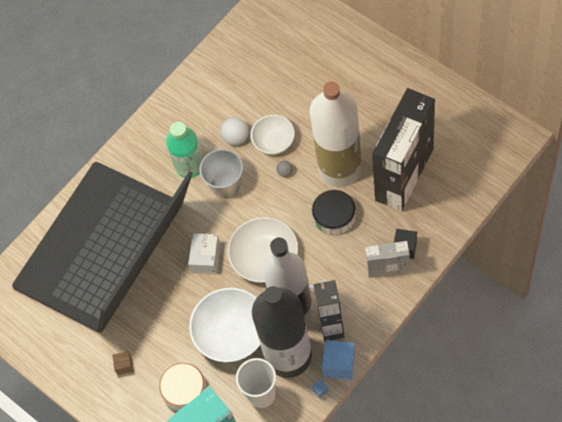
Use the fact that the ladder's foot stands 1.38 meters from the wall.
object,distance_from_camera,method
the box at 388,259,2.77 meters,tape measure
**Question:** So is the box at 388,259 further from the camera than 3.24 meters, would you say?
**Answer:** no

